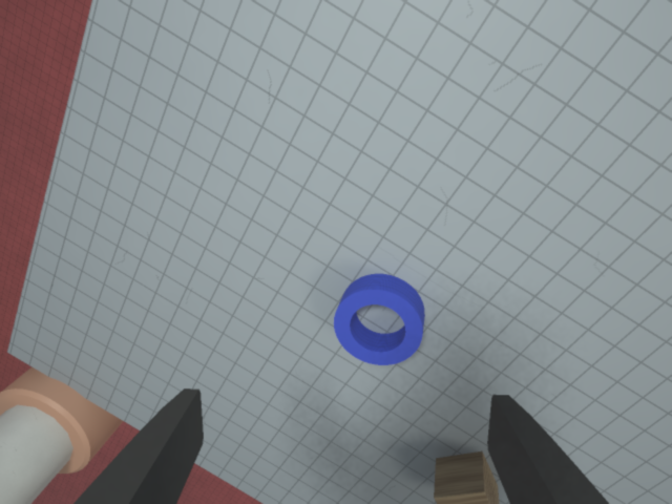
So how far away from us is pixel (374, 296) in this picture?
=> 270 mm.
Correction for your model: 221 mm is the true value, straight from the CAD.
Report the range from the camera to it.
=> 221 mm.
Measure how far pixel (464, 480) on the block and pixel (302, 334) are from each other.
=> 112 mm.
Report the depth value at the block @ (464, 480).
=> 253 mm.
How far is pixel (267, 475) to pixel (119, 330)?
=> 130 mm.
